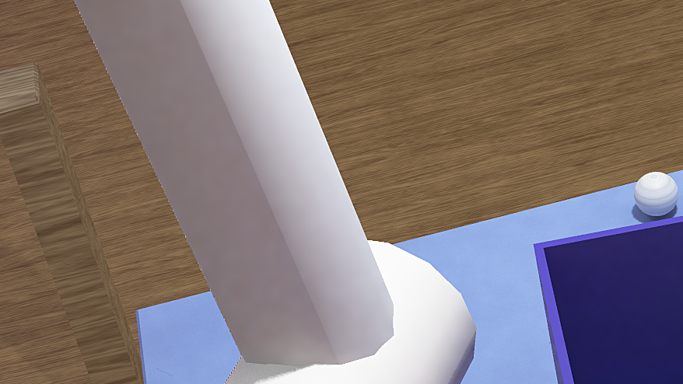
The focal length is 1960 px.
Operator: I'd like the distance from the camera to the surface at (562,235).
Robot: ~1189 mm.
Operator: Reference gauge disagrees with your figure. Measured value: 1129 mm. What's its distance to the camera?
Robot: 1129 mm.
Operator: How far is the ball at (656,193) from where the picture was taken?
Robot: ~1109 mm.
